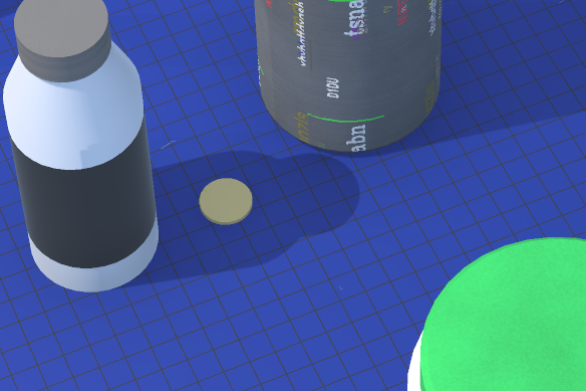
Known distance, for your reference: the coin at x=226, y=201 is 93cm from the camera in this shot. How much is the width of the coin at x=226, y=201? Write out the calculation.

Depth ≈ 93.0 cm (as stated)
Opposite edges: (200, 201), (252, 201)
Span in the image = 252 - 200 = 52 px
Focal length ≈ 2580 px
Actual span = depth × span in the image / focal length = 93.0 × 52 / 2580 = 1.9 cm
